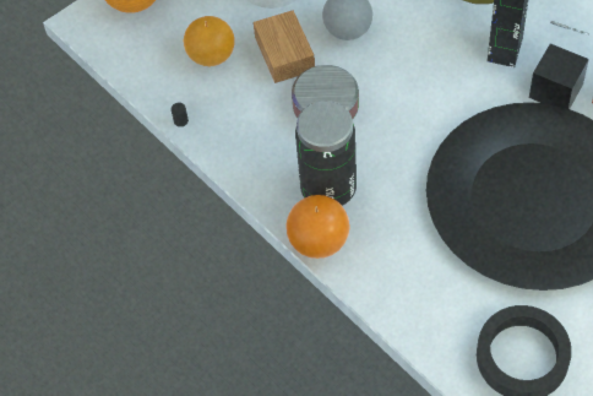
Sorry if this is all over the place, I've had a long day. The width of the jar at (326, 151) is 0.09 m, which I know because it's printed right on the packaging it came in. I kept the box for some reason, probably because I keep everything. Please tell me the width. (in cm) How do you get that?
Actual size = 9.0 cm (as stated)
No estimate is needed, so the answer is 9.0 cm.
